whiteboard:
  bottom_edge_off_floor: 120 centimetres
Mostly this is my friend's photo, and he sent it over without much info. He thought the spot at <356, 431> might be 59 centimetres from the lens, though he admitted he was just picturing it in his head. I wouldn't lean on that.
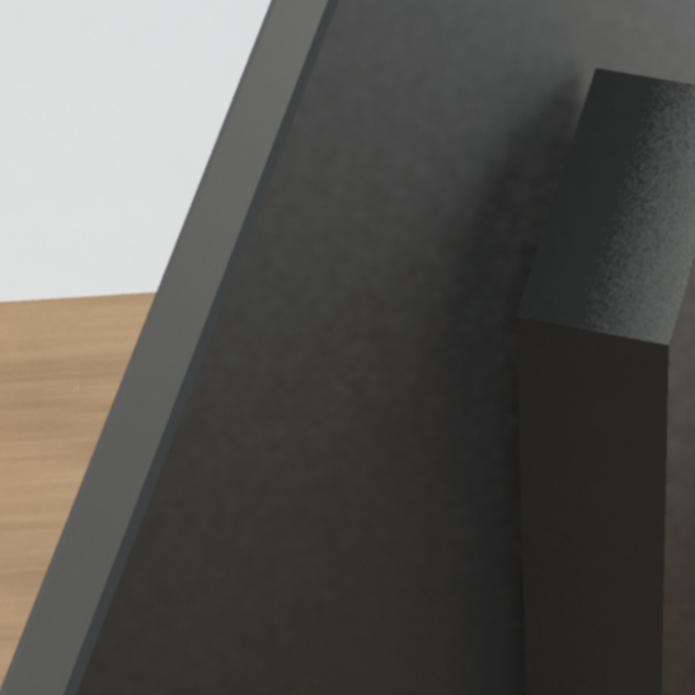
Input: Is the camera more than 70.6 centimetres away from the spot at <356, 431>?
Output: no
